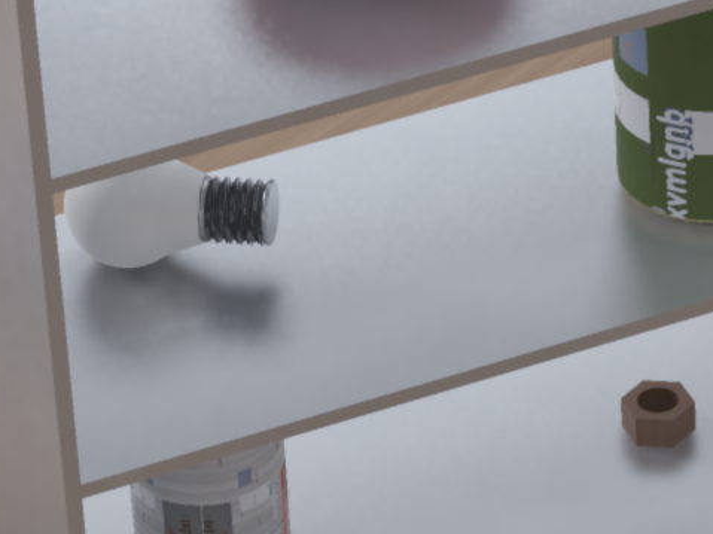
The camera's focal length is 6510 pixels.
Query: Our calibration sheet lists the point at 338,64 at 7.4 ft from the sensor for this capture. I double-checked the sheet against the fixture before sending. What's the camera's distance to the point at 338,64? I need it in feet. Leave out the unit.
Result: 7.4
